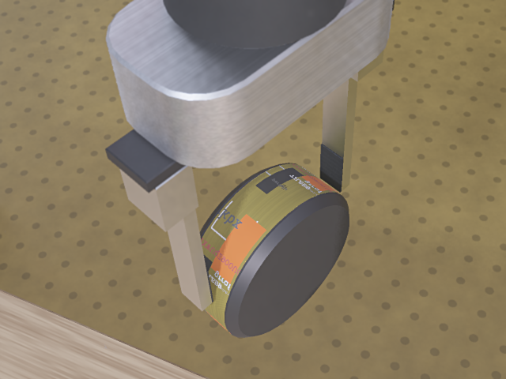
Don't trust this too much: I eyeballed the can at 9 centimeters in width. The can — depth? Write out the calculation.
Actual span ≈ 8.2 cm
Edge pixels: (211, 316), (322, 181)
Apparent span = √((322 - 211)² + (316 - 181)²) = 175 px
Focal length ≈ 790 px
Distance from the camera = focal length × actual span / apparent span = 790 × 8.2 / 175 = 37.0 cm
